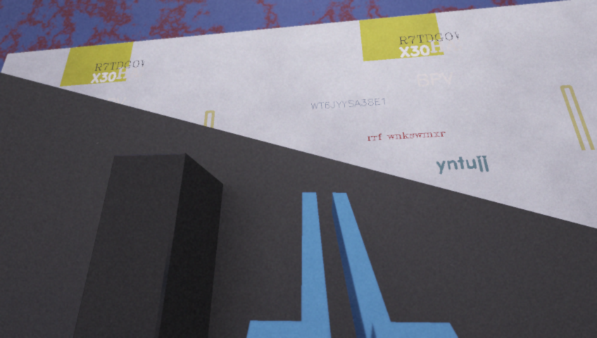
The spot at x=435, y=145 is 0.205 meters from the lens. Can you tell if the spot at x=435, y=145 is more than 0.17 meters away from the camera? yes
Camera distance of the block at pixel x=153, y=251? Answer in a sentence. The depth is 0.14 meters.
